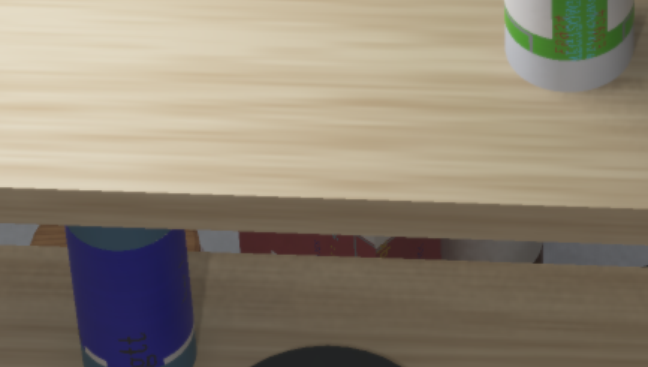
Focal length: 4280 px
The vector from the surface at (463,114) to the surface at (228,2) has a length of 10cm.
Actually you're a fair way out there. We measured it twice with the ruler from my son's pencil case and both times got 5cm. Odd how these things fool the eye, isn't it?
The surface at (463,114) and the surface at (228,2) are 5cm apart.
